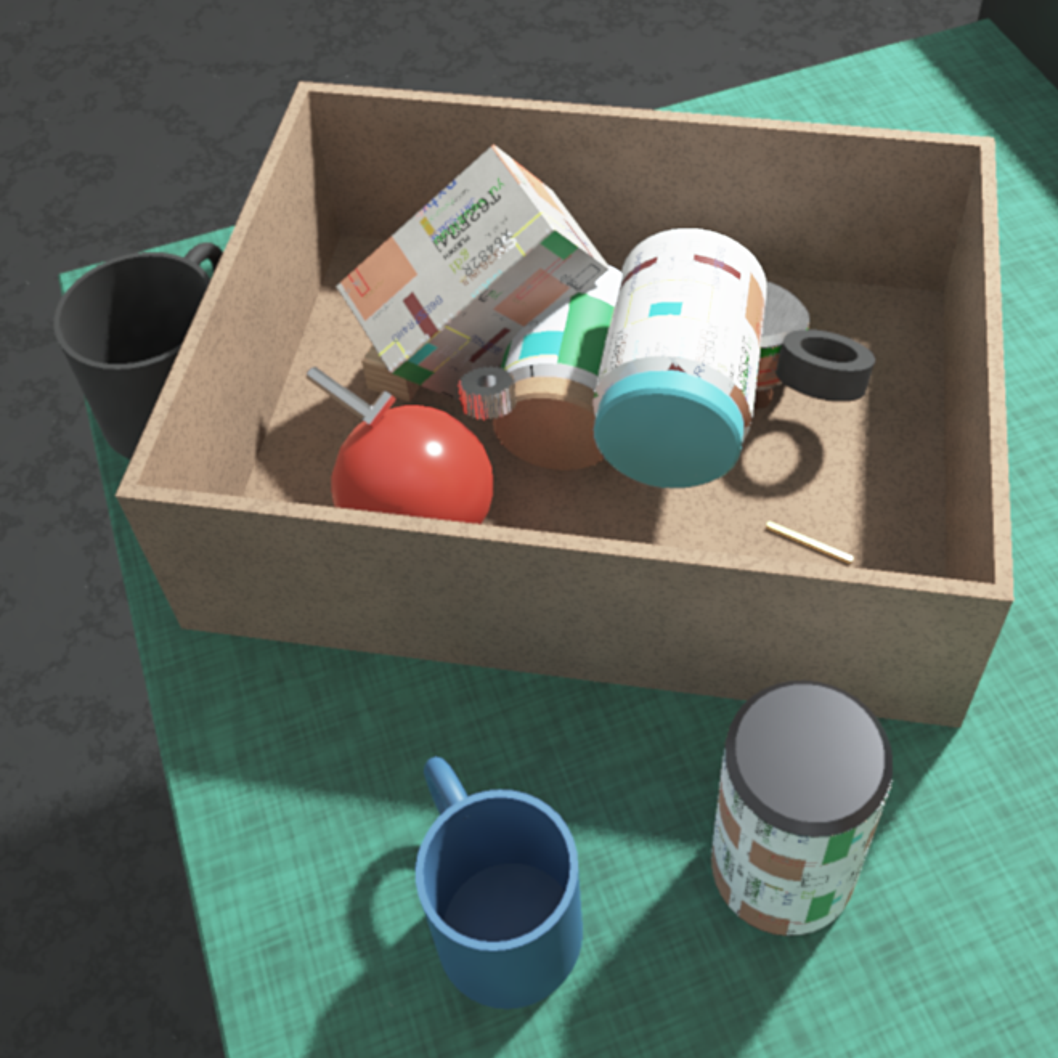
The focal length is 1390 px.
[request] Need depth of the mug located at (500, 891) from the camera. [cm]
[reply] about 63.3 centimeters
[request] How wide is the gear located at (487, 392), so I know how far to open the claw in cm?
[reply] about 2.8 centimeters
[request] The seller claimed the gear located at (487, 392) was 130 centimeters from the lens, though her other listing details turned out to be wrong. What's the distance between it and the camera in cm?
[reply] about 71.4 centimeters
